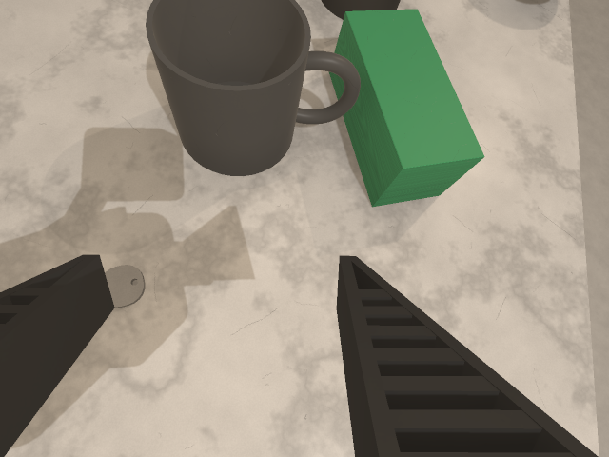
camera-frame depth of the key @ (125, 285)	20 centimeters
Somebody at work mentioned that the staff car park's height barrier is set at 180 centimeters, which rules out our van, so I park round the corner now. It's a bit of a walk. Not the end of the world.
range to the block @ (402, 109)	20.9 centimeters
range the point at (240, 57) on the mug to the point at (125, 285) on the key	16.9 centimeters
